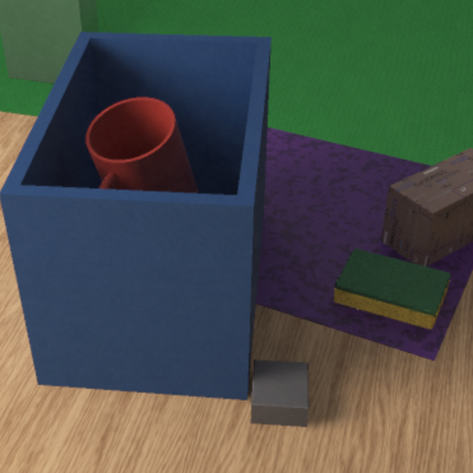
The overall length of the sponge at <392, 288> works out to 10.5 cm.
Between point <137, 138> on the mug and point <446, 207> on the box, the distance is 33.1 cm.
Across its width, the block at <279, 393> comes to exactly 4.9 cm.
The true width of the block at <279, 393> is 4.9 cm.
